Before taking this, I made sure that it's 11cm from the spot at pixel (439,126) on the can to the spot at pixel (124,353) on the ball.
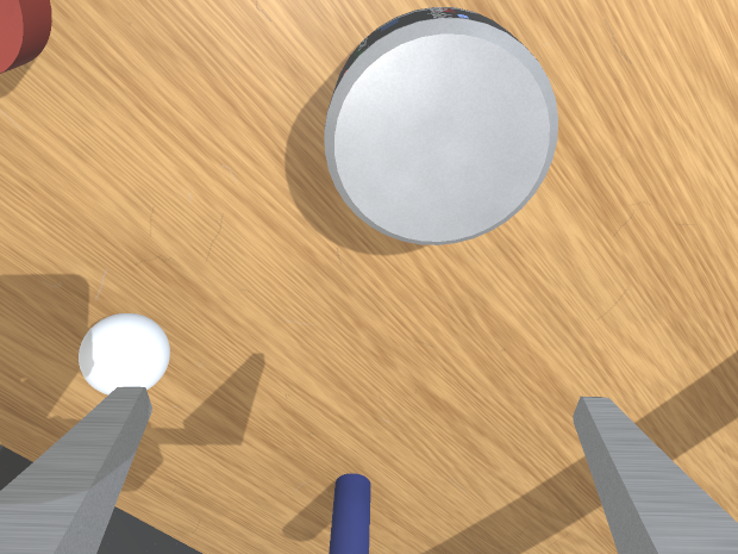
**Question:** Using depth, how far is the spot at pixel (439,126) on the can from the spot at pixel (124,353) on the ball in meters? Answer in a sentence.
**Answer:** You said it's 0.11 m.

